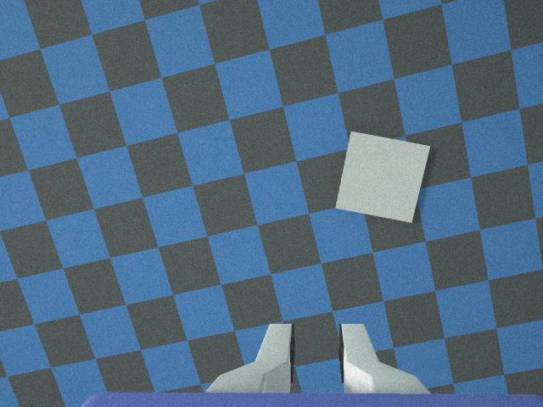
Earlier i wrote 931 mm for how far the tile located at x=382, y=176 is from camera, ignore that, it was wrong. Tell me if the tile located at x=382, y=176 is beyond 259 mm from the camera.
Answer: yes
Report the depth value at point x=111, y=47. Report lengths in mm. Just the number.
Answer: 397
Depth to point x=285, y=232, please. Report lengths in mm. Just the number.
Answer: 408
